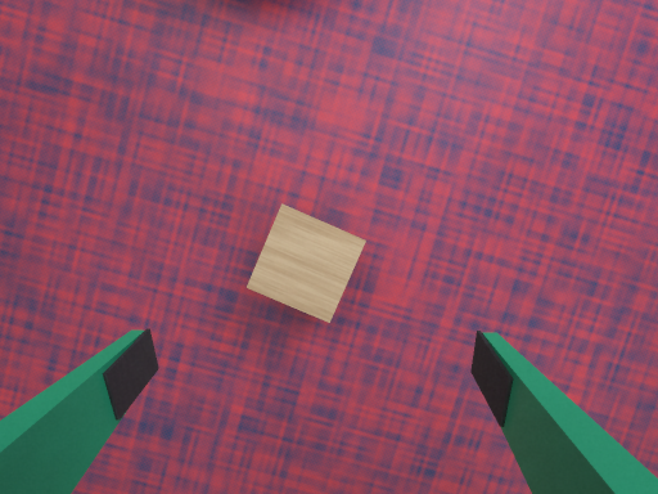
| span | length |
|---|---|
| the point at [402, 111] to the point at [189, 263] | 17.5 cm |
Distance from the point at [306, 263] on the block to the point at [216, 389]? 12.4 cm.
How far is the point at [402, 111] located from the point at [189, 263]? 17.5 cm.
